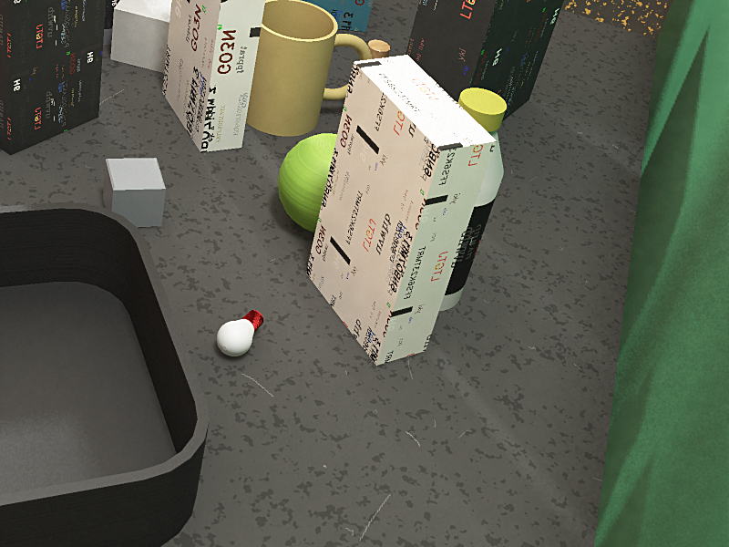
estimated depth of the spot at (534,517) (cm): 64.3
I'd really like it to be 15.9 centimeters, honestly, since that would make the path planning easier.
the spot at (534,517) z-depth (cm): 64.3
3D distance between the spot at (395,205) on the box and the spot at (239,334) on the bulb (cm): 12.6
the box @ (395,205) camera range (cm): 65.4
